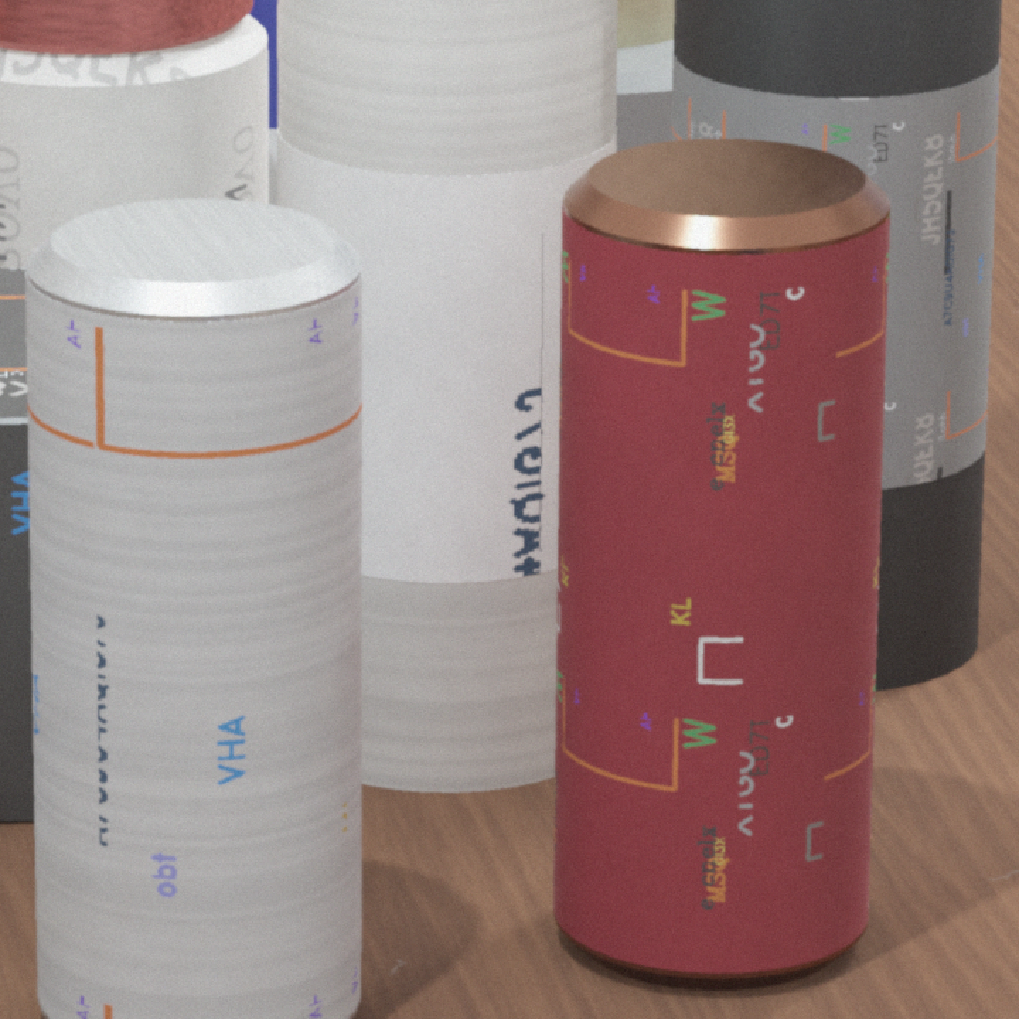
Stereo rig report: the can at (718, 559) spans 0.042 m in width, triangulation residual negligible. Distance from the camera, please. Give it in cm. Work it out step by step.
True size ~ 4.2 cm (your figure)
Edge pixels: (558, 561), (878, 567)
Size in pixels = sqrt((878 - 558)**2 + (567 - 561)**2) = 320 px
Focal length ~ 6280 px
Depth = focal length * true size / size in pixels = 6280 * 4.2 / 320 = 82.4 cm
